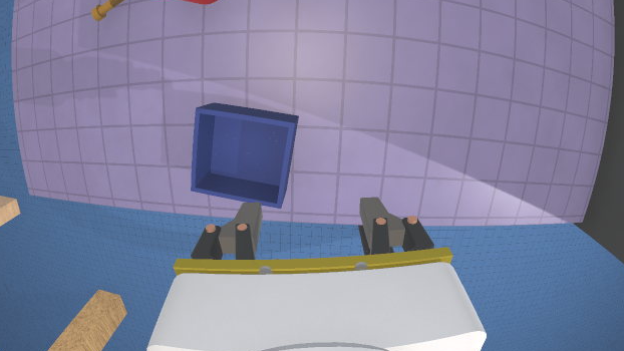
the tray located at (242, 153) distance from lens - 309 millimeters.
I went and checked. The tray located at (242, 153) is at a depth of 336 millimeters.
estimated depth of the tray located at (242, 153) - 336 millimeters.
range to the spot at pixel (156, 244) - 1232 millimeters.
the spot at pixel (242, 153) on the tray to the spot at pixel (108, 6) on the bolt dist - 258 millimeters.
